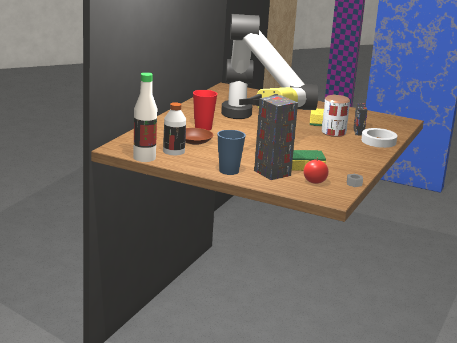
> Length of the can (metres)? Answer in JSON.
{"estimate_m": 0.12}
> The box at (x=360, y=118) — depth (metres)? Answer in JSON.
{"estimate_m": 2.58}
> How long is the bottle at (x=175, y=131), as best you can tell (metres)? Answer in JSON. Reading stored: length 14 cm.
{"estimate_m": 0.14}
